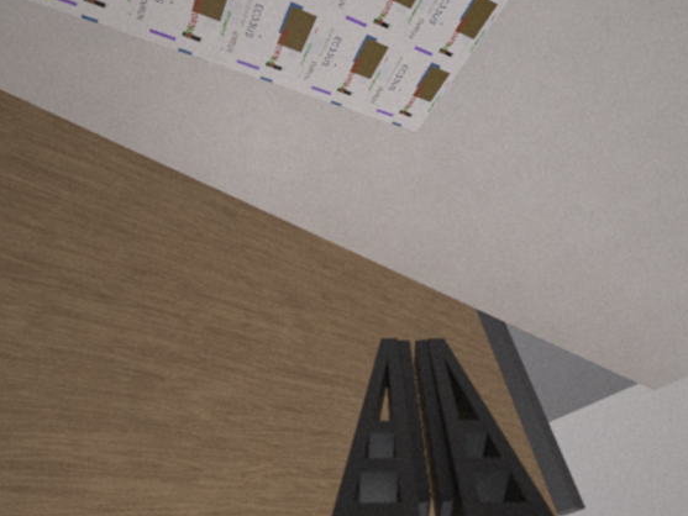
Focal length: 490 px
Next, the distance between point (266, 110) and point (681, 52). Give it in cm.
31 centimetres.
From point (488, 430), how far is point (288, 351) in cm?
75.3 centimetres.
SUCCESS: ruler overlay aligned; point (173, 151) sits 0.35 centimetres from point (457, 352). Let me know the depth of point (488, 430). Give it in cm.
7.1 centimetres.
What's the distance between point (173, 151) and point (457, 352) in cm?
That 0.35 centimetres doesn't fit this picture. I'd estimate 99.9 centimetres.
